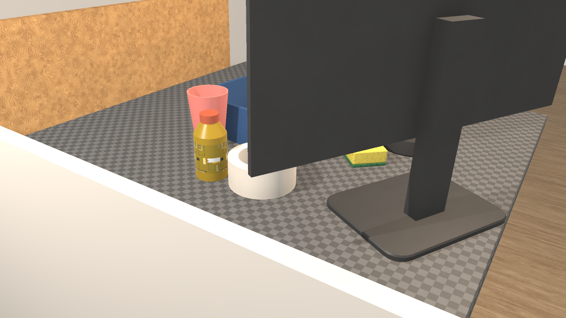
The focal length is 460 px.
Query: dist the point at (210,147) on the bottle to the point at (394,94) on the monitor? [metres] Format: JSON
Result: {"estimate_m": 0.302}
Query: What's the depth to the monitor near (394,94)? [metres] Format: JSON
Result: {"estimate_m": 0.562}
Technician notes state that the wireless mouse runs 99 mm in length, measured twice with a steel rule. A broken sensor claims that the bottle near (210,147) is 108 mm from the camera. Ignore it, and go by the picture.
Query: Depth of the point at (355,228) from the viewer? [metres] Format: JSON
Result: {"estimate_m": 0.629}
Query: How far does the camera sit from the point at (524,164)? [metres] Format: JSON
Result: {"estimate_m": 0.833}
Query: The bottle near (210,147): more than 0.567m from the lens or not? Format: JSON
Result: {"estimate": true}
